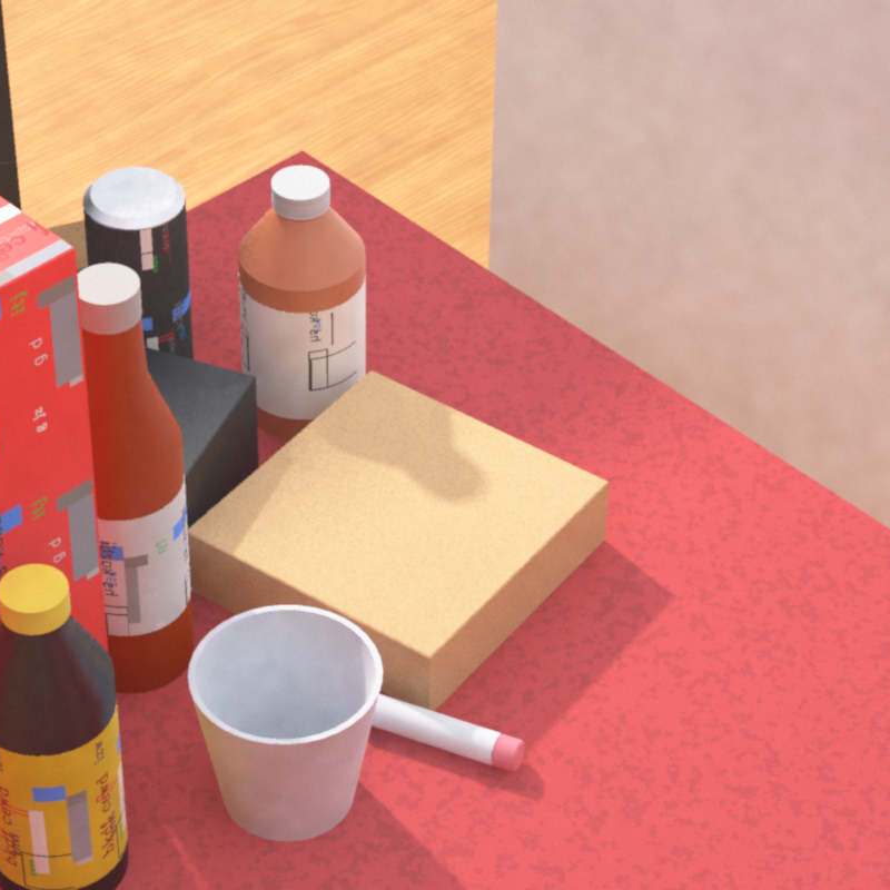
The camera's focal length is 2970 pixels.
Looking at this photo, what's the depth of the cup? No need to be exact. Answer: Around 141 centimeters.
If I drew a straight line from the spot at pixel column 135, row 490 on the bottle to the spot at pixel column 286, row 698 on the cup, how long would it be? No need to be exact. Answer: approx 13 centimeters
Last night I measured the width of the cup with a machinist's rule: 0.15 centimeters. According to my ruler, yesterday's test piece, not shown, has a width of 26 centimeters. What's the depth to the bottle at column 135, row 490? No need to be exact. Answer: The bottle at column 135, row 490 sits about 137 centimeters away.
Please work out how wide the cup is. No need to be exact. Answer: 0.15 centimeters can't be right. It looks like about 8 centimeters.
